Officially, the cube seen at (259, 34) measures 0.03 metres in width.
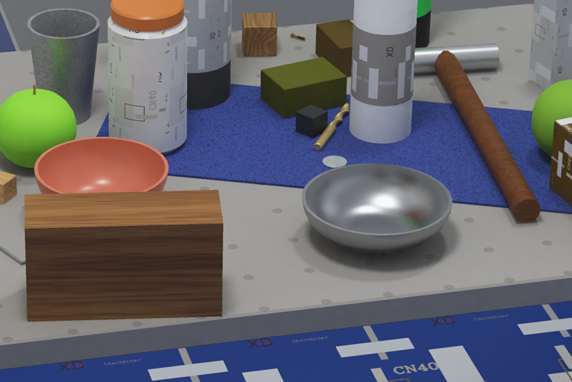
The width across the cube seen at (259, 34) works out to 0.03 metres.
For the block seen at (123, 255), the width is 0.09 metres.
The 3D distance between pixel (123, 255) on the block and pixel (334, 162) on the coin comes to 0.29 metres.
